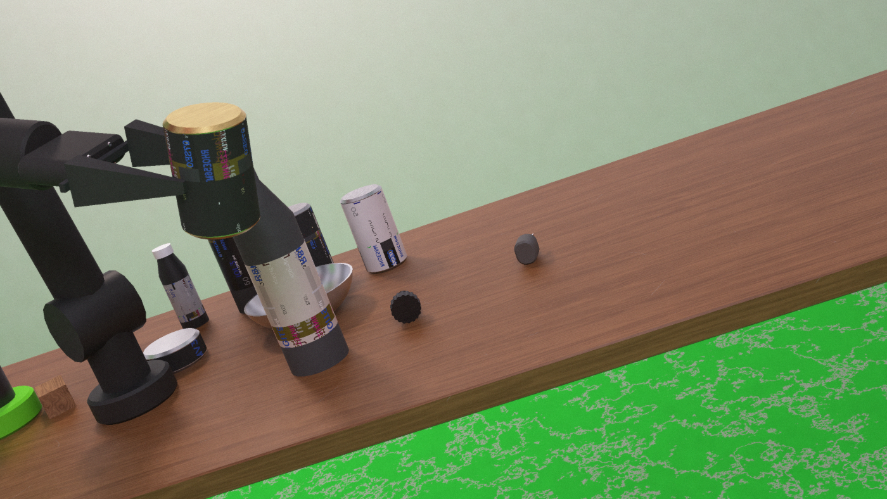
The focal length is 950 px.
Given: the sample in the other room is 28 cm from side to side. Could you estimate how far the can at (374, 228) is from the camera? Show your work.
Real size ≈ 6.4 cm
Edge pixels: (354, 237), (394, 221)
Size in the image = √((394 − 354)² + (237 − 221)²) = 43 px
Distance = focal length × real size ÷ size in the image = 950 × 6.4 ÷ 43 = 141.4 cm
